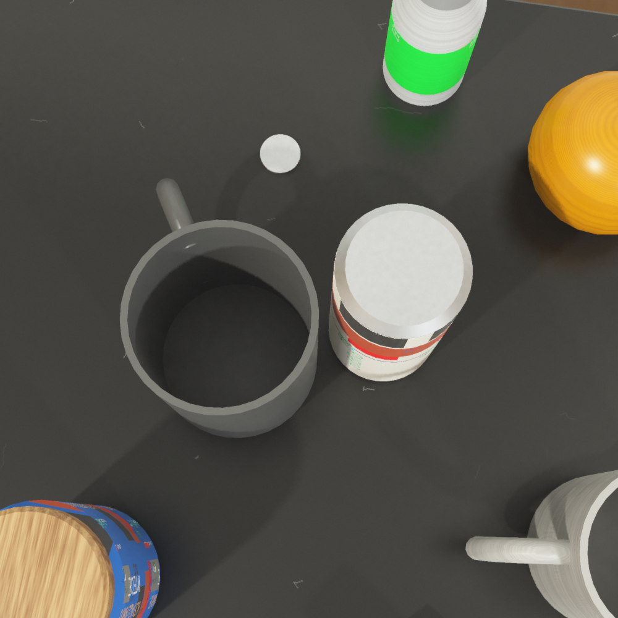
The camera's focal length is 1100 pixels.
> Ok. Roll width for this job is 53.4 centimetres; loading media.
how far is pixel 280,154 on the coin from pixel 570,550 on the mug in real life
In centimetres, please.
24.6 centimetres
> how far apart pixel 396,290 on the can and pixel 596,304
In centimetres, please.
17.5 centimetres
